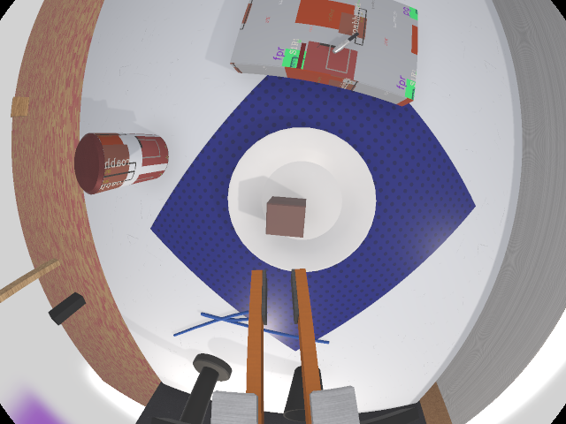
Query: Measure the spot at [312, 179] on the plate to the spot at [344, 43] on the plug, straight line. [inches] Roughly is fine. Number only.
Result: 6
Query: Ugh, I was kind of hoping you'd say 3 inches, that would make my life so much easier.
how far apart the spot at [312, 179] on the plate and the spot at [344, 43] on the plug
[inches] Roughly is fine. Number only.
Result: 6
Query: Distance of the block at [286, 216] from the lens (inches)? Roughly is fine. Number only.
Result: 9
